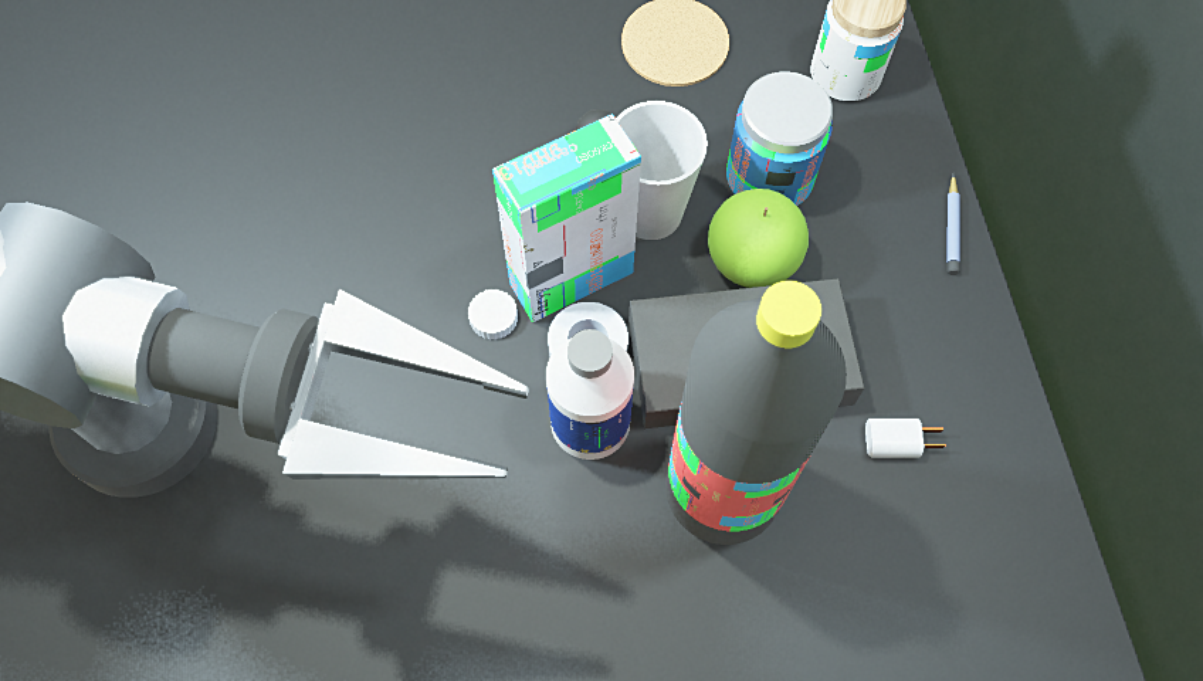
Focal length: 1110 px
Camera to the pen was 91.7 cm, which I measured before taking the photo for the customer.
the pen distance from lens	91.7 cm.
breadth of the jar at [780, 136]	7.2 cm.
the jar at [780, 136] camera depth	84.5 cm.
